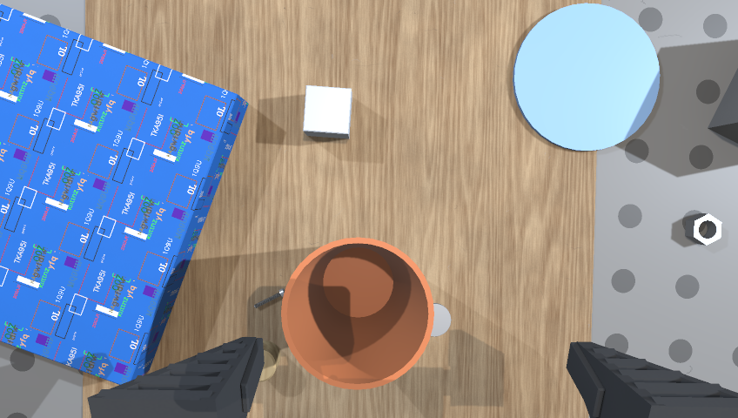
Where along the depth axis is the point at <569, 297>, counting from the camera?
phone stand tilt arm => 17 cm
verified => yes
38.1 cm.

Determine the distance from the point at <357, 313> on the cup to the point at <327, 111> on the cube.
14.1 cm.

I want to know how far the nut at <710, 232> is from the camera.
37.8 cm.

